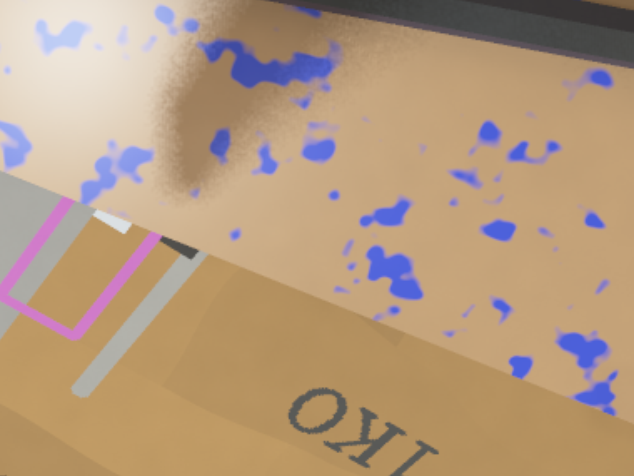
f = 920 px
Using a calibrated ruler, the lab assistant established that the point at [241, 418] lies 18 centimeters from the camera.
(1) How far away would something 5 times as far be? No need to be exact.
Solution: 90 centimeters.
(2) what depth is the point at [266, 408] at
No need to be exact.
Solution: 18 centimeters.
